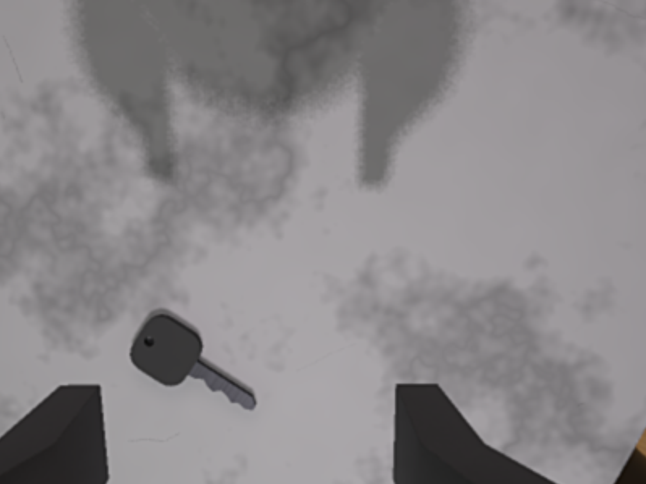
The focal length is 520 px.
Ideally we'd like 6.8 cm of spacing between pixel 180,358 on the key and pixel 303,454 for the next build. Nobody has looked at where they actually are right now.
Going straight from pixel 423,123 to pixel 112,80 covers 10.7 cm.
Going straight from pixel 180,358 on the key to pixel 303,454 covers 6 cm.
